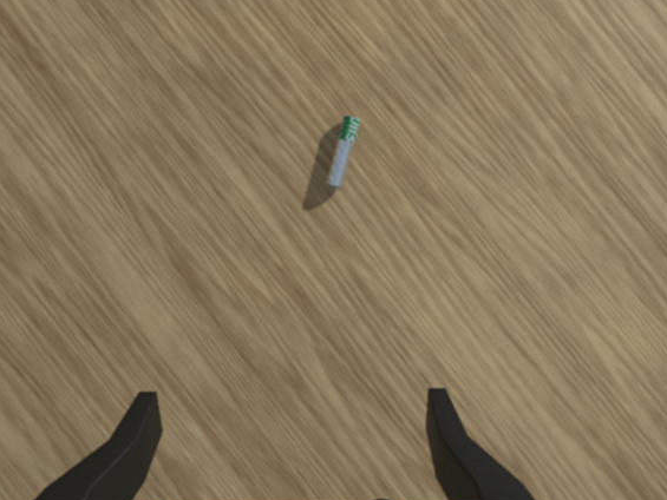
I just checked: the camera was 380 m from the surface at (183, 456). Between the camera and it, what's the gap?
I think there's been a mix-up: it looks like 383 millimeters, not 380 m.

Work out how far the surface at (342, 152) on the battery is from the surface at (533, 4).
151 millimeters.

